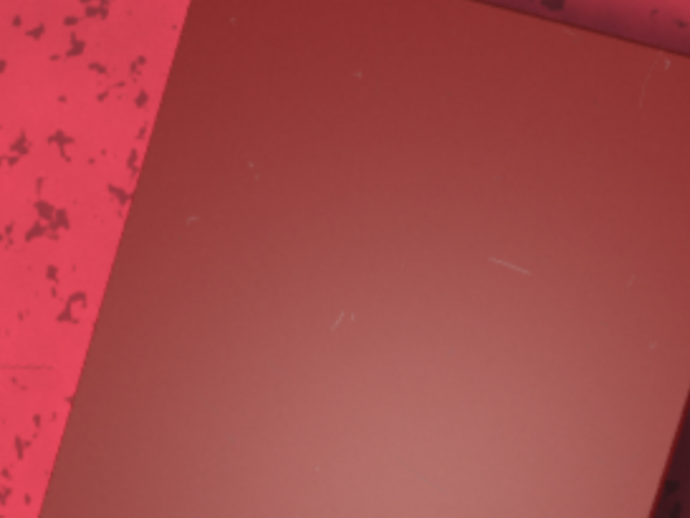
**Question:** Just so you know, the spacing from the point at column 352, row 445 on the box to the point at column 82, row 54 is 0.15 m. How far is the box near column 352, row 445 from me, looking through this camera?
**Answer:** The depth is 0.129 m.

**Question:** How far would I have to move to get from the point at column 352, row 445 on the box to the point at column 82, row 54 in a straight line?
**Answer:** Using the given value, 0.15 m.

